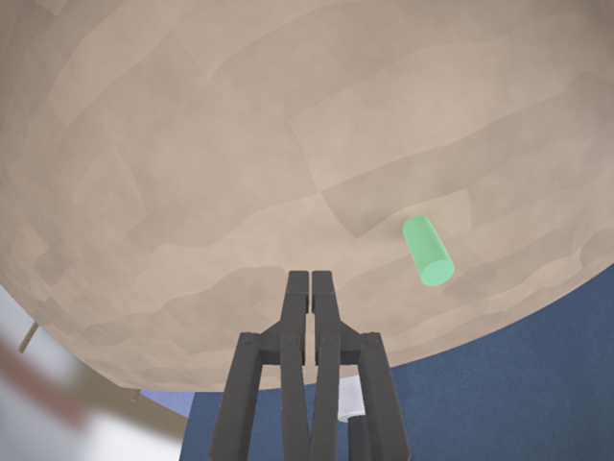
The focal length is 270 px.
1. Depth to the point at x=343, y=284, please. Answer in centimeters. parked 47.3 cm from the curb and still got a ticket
About 22.4 cm.
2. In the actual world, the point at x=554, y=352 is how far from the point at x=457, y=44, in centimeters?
About 65.5 cm.
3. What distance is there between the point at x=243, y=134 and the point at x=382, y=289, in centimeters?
About 17 cm.
